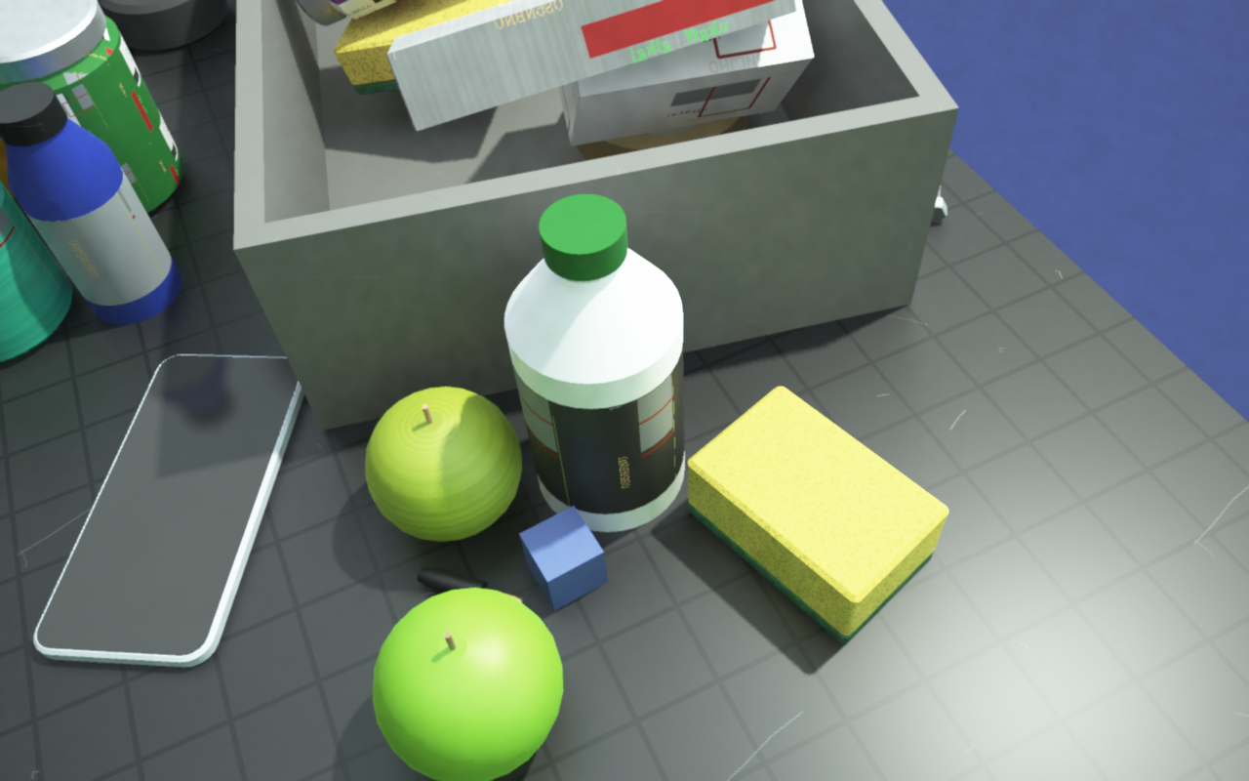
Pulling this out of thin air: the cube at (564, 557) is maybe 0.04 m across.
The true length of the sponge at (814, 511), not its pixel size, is 0.09 m.
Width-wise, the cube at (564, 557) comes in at 0.03 m.
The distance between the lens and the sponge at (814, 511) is 0.4 m.
